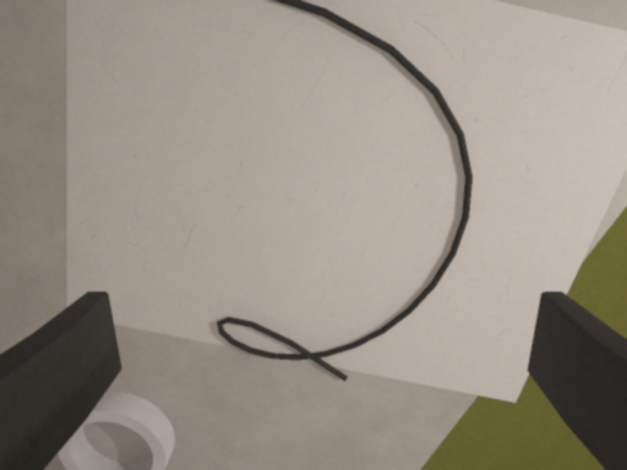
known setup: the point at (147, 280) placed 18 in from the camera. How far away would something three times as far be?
54 in
